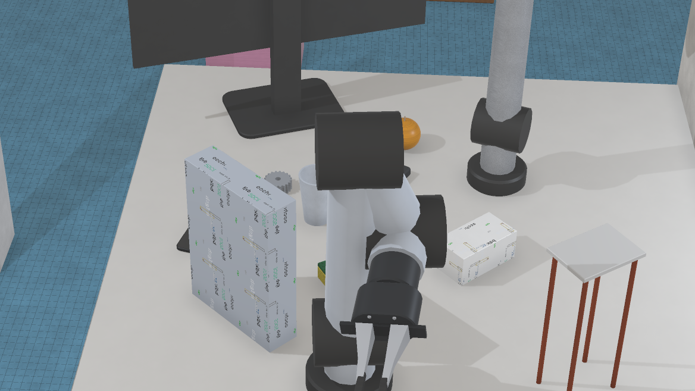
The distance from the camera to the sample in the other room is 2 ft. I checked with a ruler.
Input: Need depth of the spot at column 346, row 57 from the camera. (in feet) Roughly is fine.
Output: 16
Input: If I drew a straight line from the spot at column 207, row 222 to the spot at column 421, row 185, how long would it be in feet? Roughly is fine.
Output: 2
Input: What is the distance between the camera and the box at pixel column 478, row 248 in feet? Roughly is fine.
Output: 8
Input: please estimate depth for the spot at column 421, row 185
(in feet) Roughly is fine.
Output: 9
